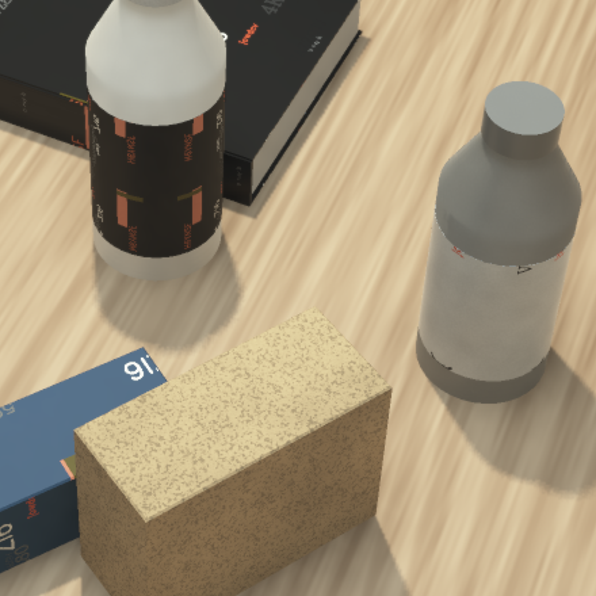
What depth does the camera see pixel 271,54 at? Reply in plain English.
Close to 90.9 cm.
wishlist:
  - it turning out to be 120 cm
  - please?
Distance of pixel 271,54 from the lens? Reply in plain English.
90.9 cm.
